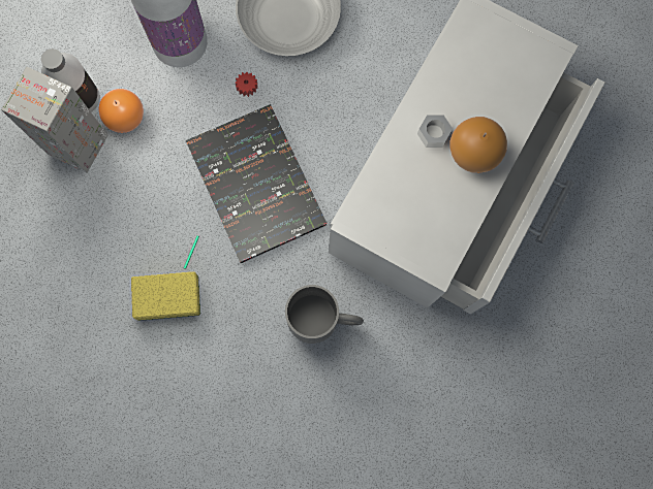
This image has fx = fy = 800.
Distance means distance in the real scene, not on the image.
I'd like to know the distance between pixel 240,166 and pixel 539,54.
18.2 inches
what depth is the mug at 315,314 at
46.7 inches
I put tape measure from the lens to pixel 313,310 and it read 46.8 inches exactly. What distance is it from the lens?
46.8 inches
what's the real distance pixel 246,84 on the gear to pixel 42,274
16.8 inches
